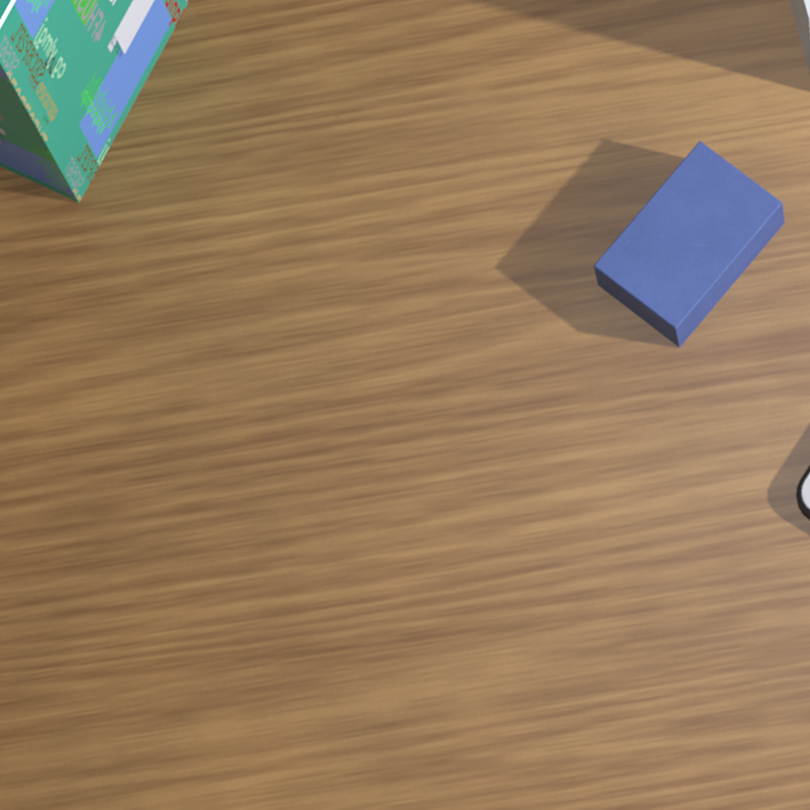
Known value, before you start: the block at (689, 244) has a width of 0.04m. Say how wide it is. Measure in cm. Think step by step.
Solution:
Actual size ≈ 4.0 cm (given)
So the width is 4.0 cm.
